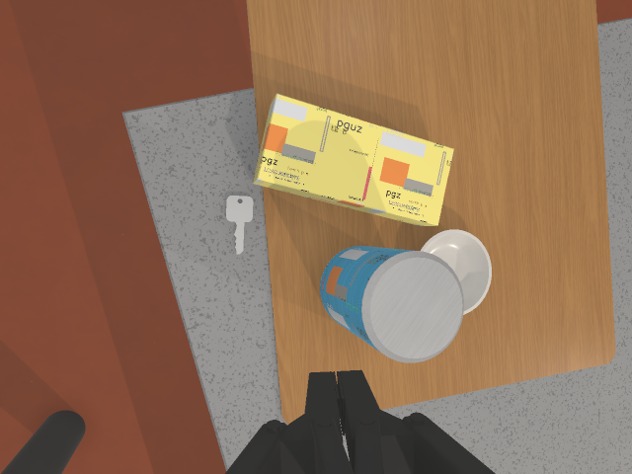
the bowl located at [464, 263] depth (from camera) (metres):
0.407
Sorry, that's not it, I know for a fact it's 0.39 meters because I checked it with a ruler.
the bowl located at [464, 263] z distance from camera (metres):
0.39
